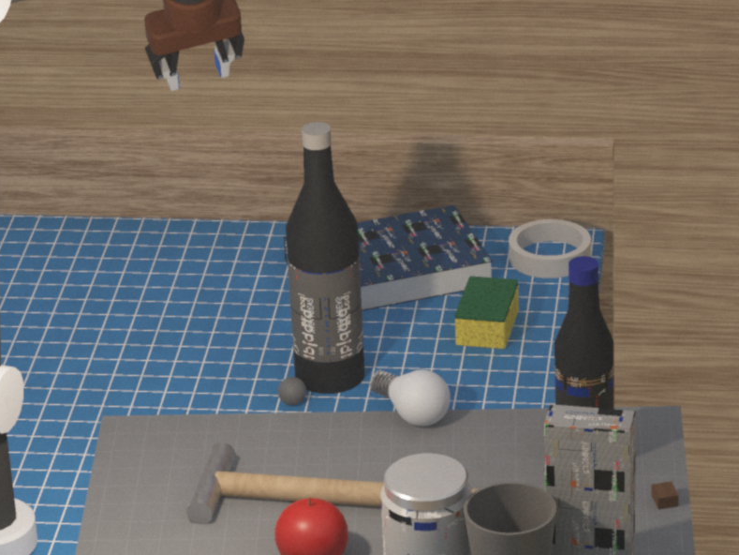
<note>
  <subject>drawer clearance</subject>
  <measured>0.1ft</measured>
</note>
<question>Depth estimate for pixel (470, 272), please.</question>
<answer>11.5ft</answer>
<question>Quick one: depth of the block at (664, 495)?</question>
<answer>10.3ft</answer>
